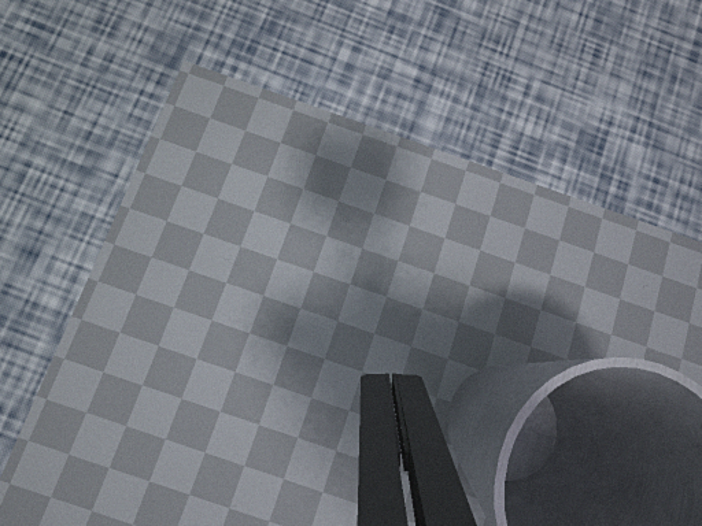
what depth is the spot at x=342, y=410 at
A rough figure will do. 21 cm.
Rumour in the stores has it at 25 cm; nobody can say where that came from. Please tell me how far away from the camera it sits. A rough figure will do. 21 cm.
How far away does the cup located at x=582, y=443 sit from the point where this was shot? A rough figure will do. 19 cm.
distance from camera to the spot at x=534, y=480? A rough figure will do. 20 cm.
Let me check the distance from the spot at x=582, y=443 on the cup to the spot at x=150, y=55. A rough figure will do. 30 cm.
